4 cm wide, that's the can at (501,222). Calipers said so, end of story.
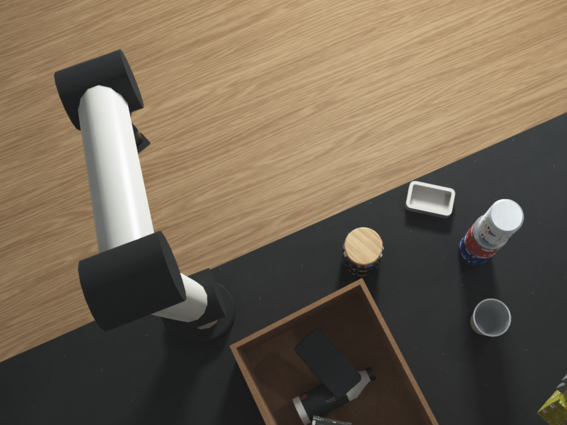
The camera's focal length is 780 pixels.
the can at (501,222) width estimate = 4 cm
